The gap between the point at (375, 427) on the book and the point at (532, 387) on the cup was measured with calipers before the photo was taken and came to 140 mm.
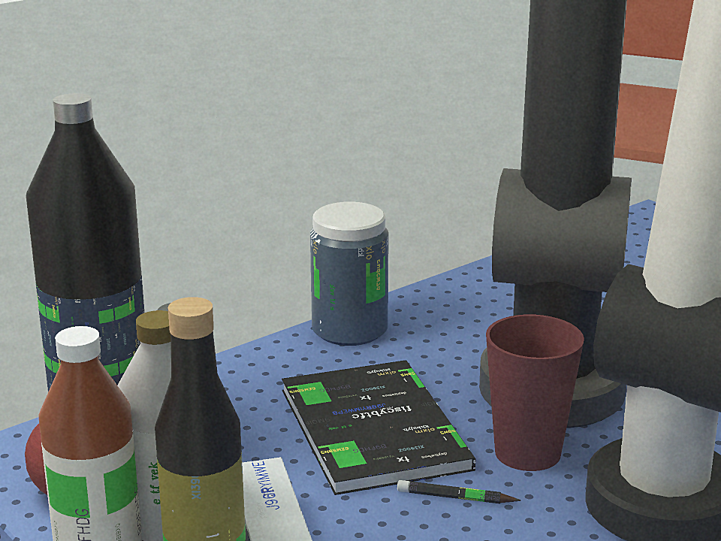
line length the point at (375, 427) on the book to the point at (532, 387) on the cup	140 mm
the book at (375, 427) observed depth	1038 mm
